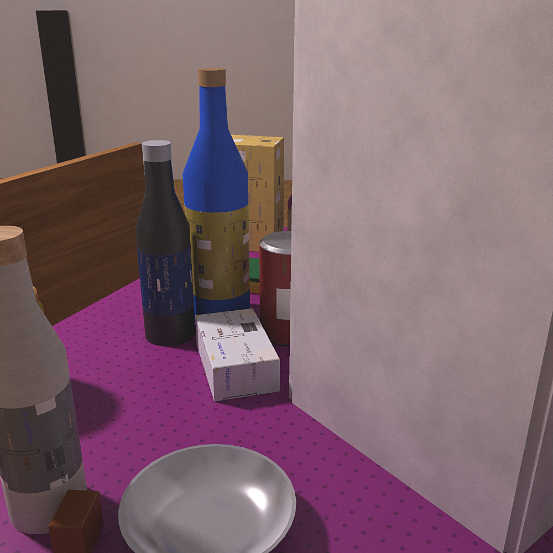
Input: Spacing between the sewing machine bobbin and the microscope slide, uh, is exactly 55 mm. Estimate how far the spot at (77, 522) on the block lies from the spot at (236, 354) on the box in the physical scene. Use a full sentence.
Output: The vector from the spot at (236, 354) on the box to the spot at (77, 522) on the block has a length of 240 mm.
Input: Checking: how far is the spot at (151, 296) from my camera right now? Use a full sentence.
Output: The z-distance from the camera to the spot at (151, 296) is 706 mm.
